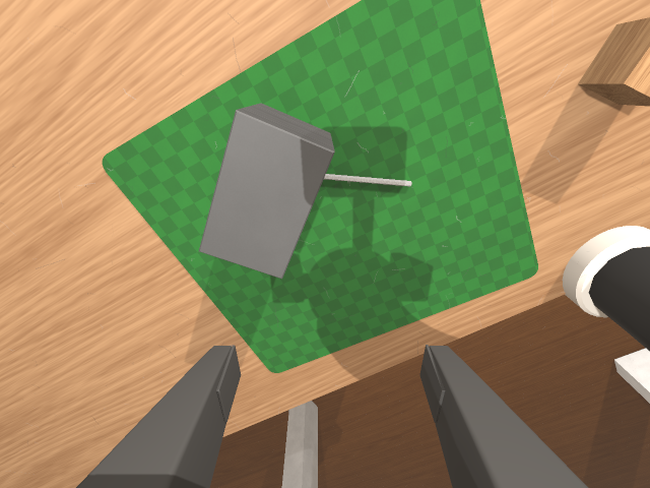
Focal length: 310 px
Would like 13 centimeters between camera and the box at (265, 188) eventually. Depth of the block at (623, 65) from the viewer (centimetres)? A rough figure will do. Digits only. 20
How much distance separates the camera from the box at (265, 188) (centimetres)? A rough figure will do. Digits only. 18
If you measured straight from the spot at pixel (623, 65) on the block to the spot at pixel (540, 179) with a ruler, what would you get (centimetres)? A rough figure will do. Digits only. 9
